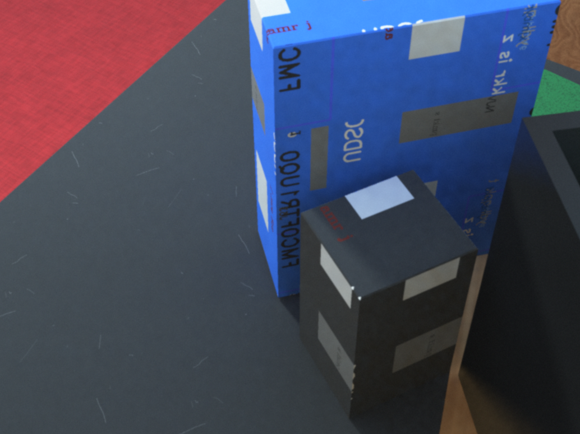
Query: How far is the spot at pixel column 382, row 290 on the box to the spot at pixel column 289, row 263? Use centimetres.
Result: 13 centimeters.
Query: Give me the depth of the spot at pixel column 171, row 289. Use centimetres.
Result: 63.6 centimeters.
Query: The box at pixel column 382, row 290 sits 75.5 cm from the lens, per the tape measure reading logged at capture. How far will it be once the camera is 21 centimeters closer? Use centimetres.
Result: 54.5 centimeters.
